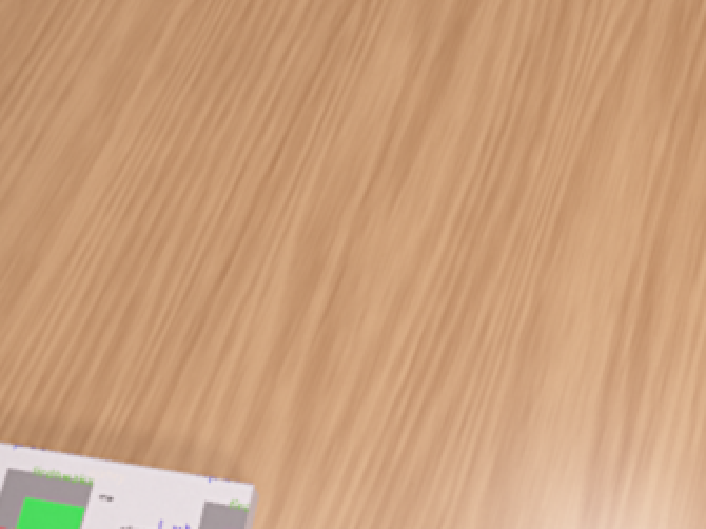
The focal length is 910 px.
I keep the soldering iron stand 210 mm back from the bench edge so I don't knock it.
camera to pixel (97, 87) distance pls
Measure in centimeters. Pixel (97, 87) sits about 40.8 cm away.
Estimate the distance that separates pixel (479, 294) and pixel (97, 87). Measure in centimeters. About 19.2 cm, straight-line.
